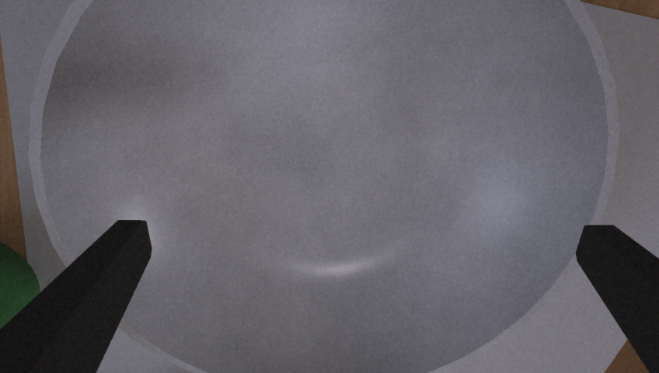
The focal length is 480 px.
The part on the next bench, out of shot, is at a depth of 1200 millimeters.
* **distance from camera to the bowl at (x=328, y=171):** 174 millimeters
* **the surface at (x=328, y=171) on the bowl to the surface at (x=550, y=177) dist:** 75 millimeters
